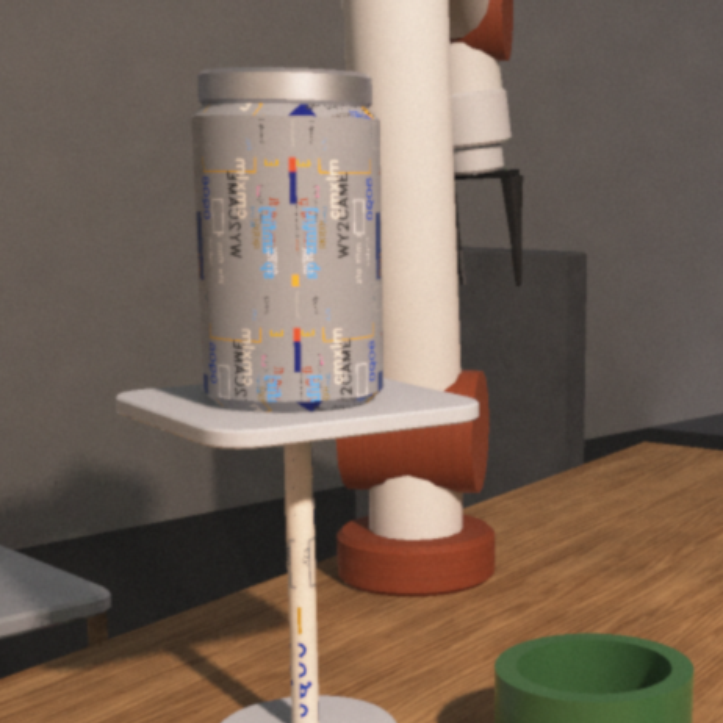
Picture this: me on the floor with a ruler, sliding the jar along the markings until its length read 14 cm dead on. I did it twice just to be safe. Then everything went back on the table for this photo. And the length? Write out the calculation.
Actual span ≈ 14.0 cm (as stated)
So the length is 14.0 cm.
